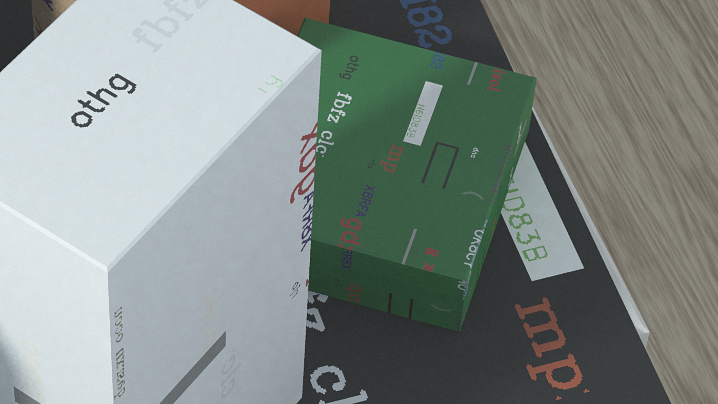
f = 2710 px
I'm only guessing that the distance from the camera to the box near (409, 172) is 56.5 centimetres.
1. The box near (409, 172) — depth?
83.8 centimetres
